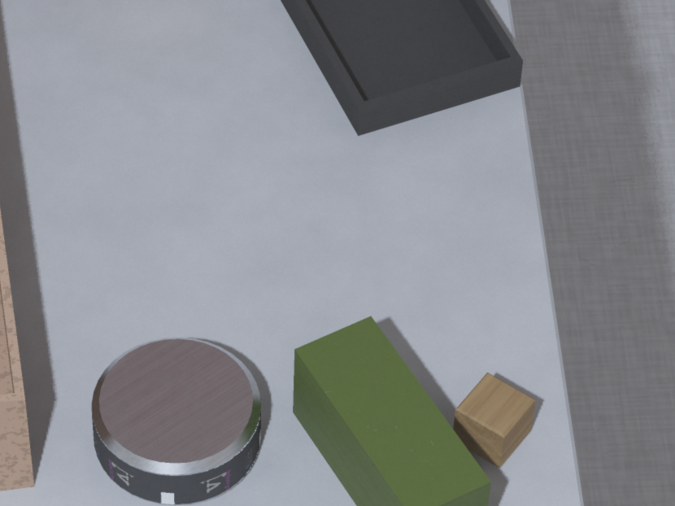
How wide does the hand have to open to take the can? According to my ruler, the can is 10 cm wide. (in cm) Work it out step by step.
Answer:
Real span ~ 10.0 cm (given)
So the width is 10.0 cm.
